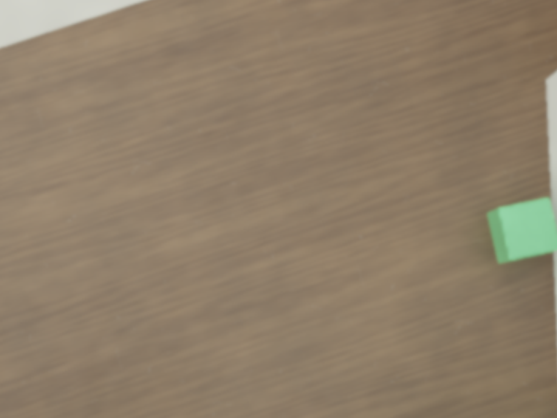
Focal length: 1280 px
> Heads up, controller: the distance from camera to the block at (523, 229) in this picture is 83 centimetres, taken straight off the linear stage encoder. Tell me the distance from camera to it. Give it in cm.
83 centimetres.
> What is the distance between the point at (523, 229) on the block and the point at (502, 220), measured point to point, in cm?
1.5 centimetres.
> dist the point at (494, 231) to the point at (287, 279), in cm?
14 centimetres.
